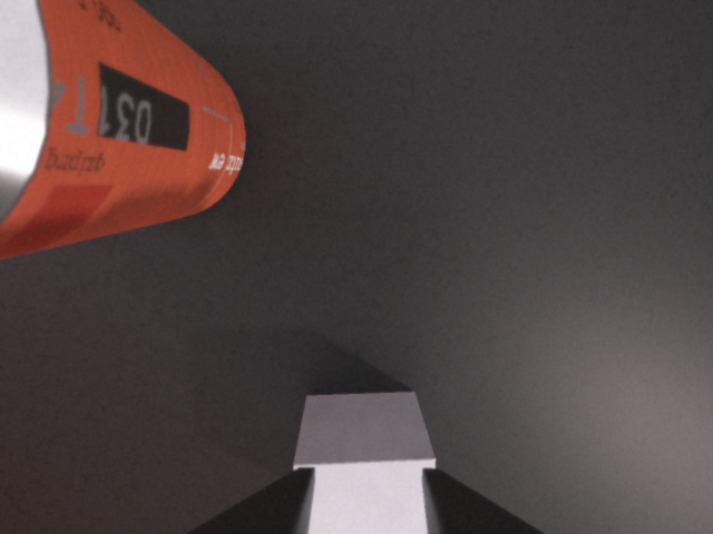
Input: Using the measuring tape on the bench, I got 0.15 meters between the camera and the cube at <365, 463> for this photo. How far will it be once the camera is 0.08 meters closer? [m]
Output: 0.07 meters
